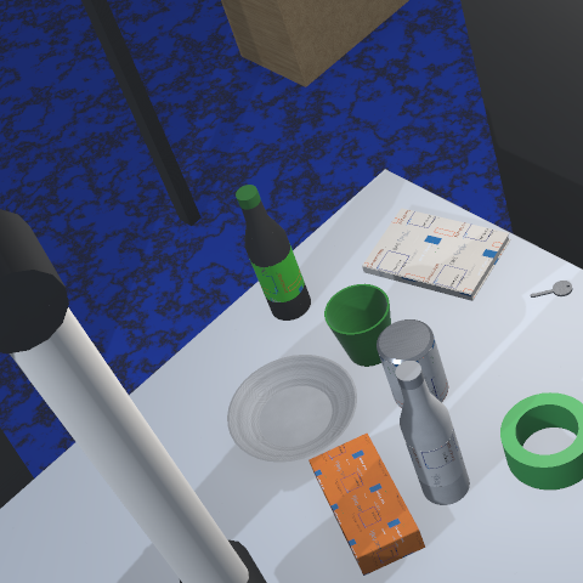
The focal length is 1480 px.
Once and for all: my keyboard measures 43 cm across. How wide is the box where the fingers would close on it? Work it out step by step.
Depth: about 181.9 cm
Opposite edges: (337, 518), (397, 489)
Apparent size = sqrt((397 - 337)^2 + (518 - 489)^2) = 67 px
Actual size = depth * apparent size / focal length = 181.9 * 67 / 1480 = 8.2 cm
